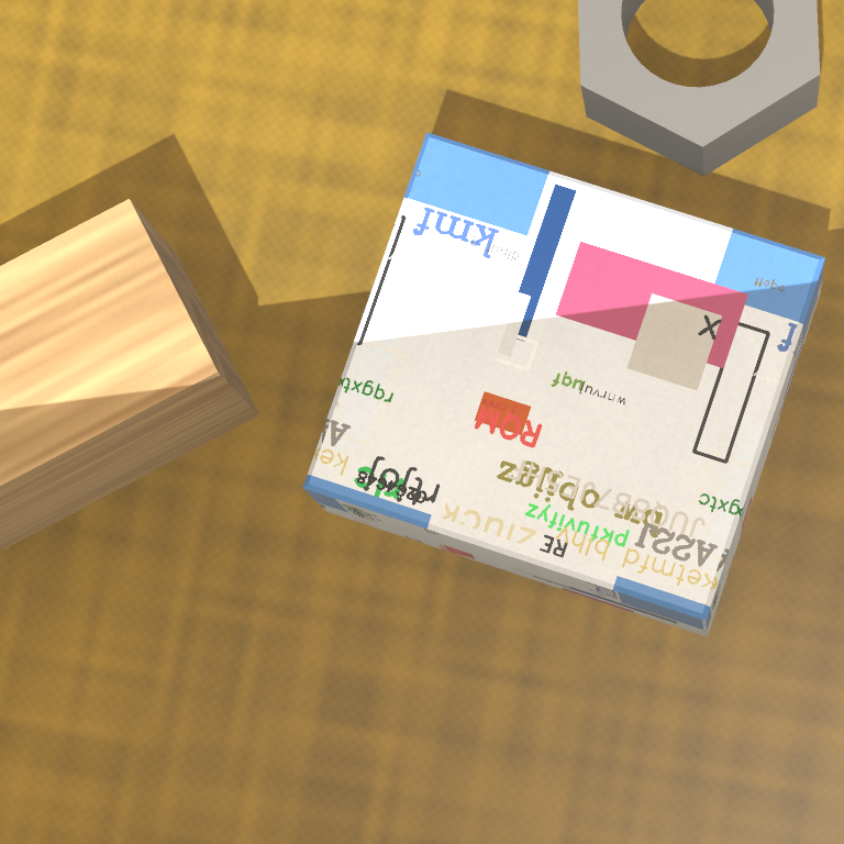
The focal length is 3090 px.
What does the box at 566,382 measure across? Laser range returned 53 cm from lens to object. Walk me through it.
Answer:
Depth = 53.0 cm (from the question)
Edge pixels: (363, 314), (768, 448)
Apparent size = √((768 - 363)² + (448 - 314)²) = 427 px
Real size = depth · apparent size / focal length = 53.0 · 427 / 3090 = 7.3 cm
